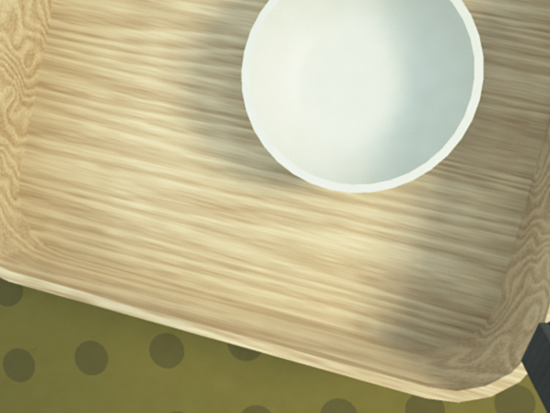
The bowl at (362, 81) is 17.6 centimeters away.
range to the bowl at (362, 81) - 17.6 centimeters
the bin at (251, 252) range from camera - 18.5 centimeters
